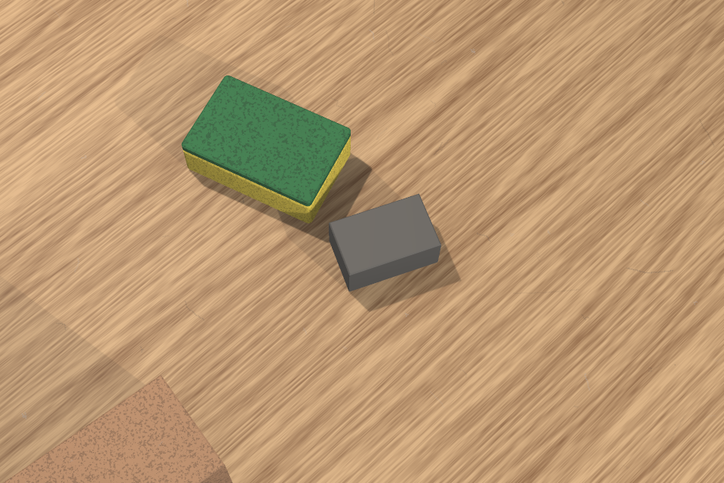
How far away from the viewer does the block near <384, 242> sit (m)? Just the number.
0.645
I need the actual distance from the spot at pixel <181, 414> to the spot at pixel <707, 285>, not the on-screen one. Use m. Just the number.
0.331
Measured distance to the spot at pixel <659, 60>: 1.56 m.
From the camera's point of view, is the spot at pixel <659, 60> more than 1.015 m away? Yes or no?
yes
